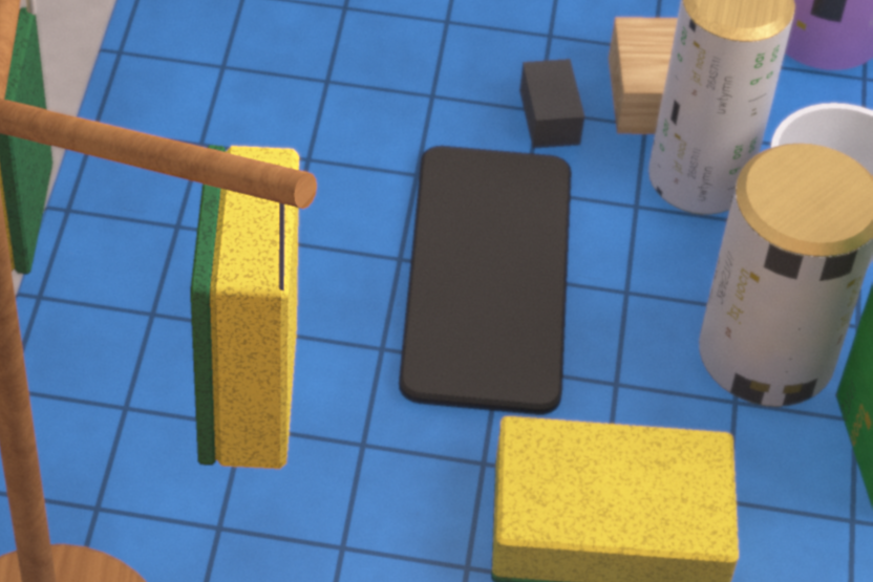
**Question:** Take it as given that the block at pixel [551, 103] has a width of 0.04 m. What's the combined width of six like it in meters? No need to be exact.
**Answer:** 0.24

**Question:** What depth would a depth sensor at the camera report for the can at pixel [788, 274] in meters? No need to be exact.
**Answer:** 1.32

